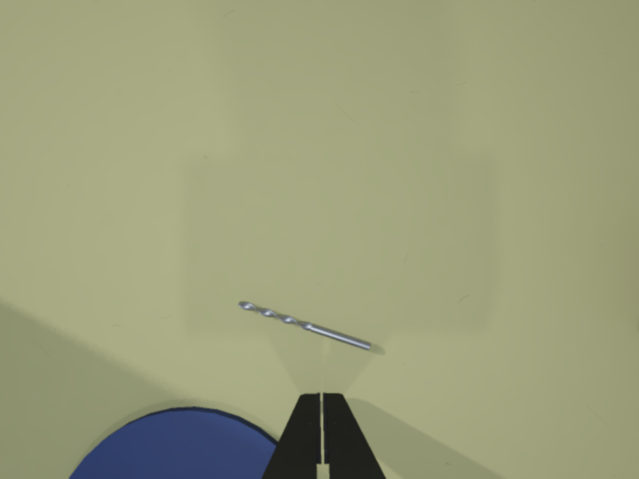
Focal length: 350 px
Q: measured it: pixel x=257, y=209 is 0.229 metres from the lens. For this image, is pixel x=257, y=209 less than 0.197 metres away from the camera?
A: no
